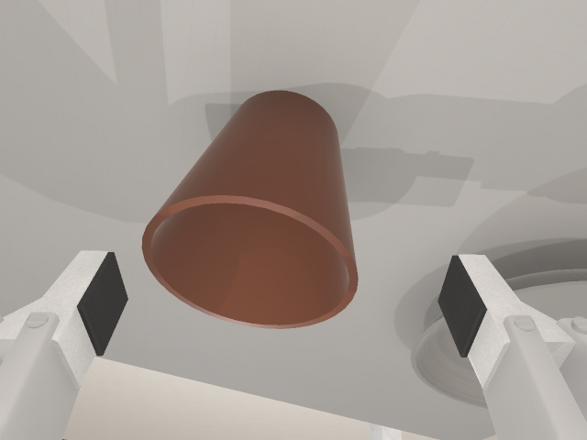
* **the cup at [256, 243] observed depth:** 18 centimeters
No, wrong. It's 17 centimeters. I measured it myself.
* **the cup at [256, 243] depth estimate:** 17 centimeters
